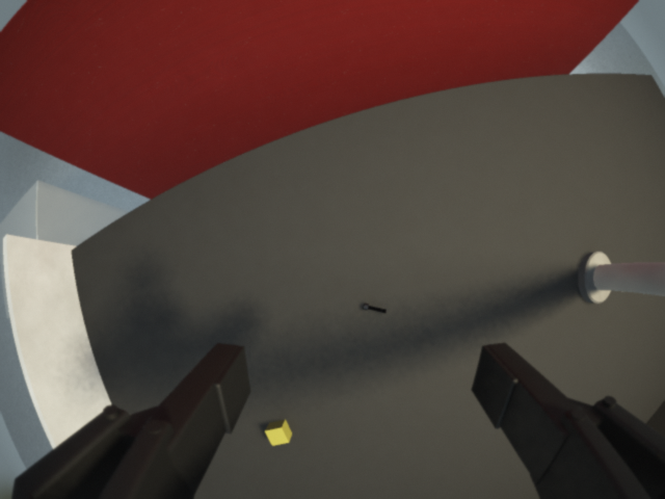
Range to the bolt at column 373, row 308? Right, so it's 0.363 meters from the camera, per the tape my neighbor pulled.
0.363 meters
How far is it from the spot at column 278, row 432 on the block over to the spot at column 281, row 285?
0.21 meters
